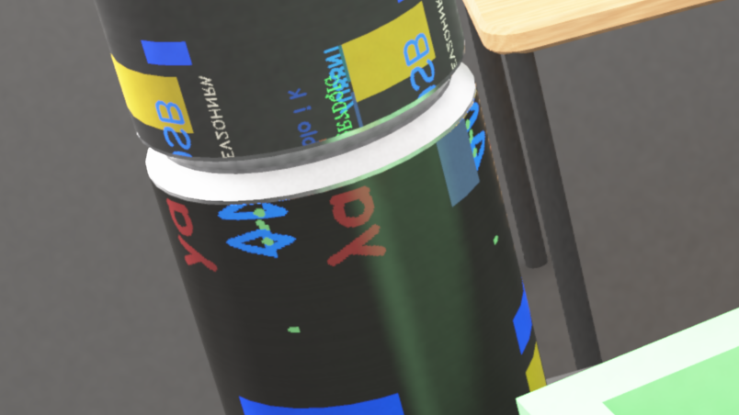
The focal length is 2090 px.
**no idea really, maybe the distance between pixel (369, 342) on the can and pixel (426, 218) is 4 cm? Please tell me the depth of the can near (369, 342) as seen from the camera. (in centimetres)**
44 cm.

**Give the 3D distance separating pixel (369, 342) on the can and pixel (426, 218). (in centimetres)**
2.9 cm.

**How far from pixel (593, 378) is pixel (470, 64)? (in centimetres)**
278.1 cm.

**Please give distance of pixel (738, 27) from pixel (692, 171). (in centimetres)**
45 cm.

